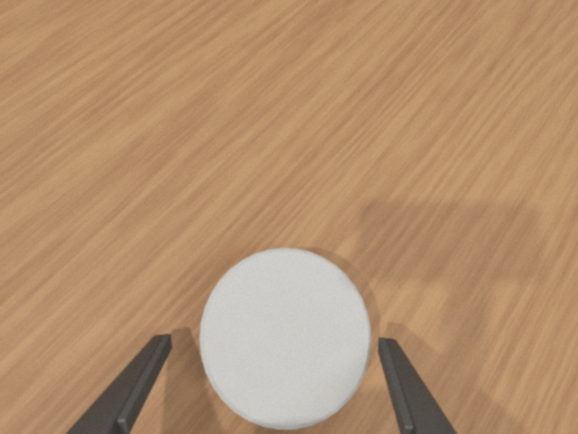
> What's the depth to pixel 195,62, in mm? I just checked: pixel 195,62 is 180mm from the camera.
180
